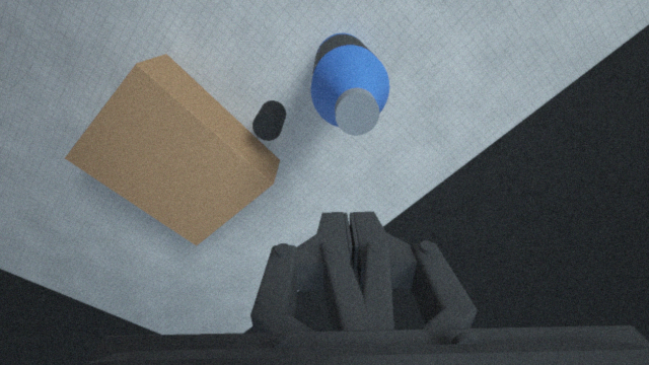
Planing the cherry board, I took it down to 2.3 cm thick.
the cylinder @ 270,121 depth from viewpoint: 35.6 cm.
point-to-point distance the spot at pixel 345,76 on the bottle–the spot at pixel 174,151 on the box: 25.1 cm.
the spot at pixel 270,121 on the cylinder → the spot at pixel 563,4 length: 37.2 cm.
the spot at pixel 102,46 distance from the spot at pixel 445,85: 44.2 cm.
